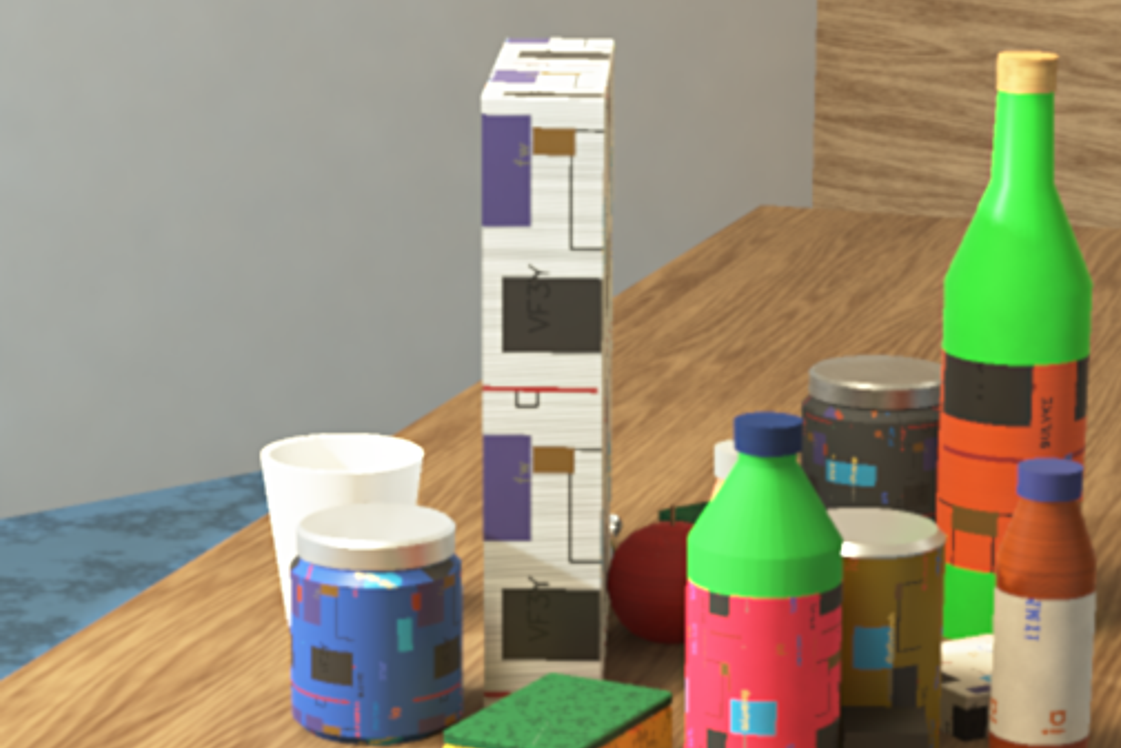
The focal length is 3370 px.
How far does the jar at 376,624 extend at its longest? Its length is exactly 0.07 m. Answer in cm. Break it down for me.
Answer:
Physical size = 7.0 cm (your figure)
So the length is 7.0 cm.
